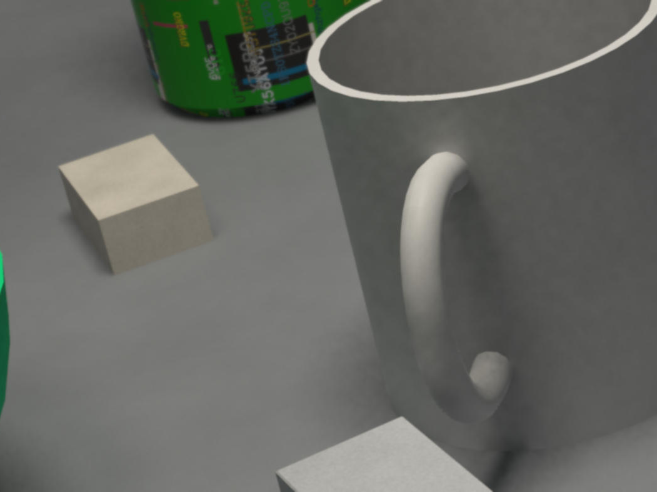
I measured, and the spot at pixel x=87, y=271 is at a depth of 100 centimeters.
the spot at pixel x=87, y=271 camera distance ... 100 centimeters
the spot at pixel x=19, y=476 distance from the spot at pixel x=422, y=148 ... 20.8 centimeters
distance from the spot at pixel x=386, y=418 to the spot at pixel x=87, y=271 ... 21.3 centimeters
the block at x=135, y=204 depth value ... 98.6 centimeters
